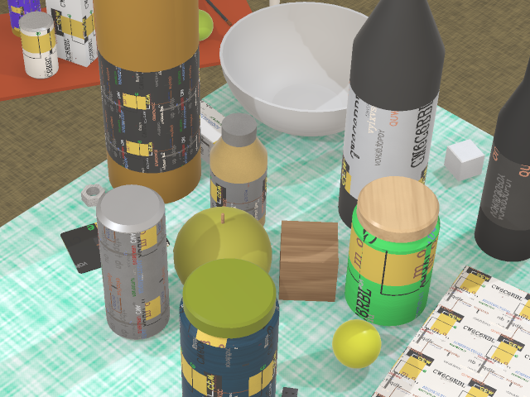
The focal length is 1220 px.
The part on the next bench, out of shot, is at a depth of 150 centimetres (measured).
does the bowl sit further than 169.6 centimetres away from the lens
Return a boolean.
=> false
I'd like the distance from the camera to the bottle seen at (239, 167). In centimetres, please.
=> The bottle seen at (239, 167) has a depth from the camera of 104.6 centimetres.
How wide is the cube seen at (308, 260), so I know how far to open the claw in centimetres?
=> The span of the cube seen at (308, 260) from edge to edge is 4.8 centimetres.
